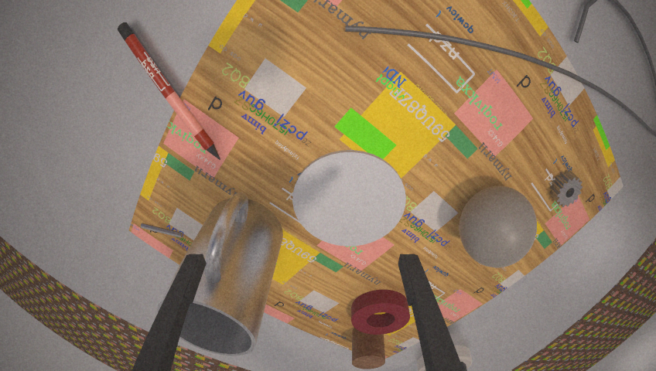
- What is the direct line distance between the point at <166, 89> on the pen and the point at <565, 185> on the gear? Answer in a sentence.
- A straight line from the point at <166, 89> on the pen to the point at <565, 185> on the gear would be 13.6 inches long.
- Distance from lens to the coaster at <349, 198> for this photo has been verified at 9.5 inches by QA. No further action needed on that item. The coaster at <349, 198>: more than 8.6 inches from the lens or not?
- Yes
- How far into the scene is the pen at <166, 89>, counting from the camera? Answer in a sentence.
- In camera coordinates, the pen at <166, 89> has a depth of 7.7 inches.
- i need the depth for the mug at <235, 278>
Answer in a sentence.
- The depth at the mug at <235, 278> is 7.2 inches.
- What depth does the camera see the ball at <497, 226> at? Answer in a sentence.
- The distance between the lens and the ball at <497, 226> is 7.3 inches.
